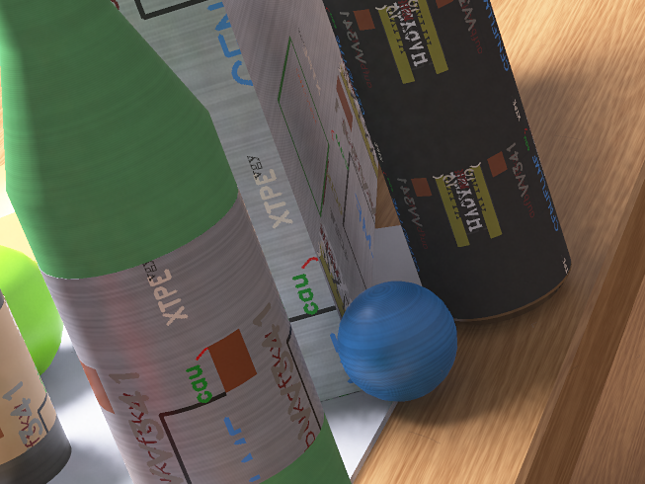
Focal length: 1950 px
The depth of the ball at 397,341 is 62.6 cm.
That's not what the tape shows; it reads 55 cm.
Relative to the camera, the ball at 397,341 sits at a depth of 55 cm.
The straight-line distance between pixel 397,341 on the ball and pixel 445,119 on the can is 6.7 cm.
